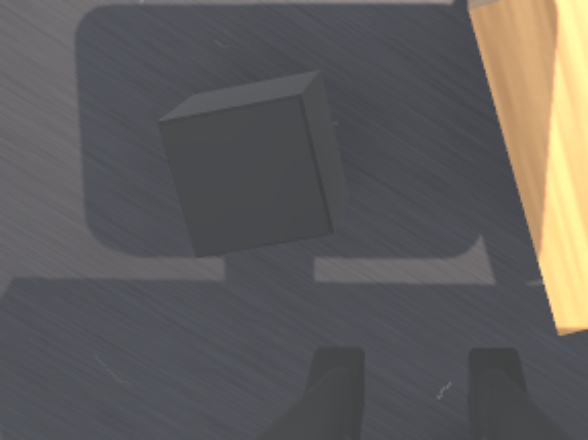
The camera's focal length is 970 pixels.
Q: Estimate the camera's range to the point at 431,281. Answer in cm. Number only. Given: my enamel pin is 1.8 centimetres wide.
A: 17.1
